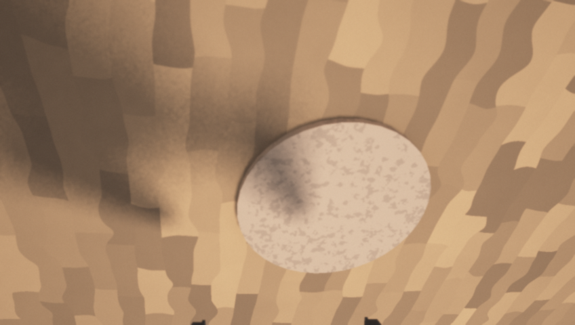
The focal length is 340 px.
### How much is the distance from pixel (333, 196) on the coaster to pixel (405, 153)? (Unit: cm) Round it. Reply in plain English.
Somewhere around 4 centimetres.

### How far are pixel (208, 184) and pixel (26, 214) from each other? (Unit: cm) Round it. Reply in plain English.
approx 9 centimetres

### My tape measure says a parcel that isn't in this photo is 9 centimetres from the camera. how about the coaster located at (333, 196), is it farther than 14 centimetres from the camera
yes

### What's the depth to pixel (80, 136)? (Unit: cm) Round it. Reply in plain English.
Estimated at 14 centimetres.

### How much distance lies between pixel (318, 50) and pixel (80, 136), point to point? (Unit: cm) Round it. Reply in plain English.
Roughly 10 centimetres.

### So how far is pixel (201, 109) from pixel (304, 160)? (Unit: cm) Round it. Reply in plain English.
Roughly 5 centimetres in a straight line.

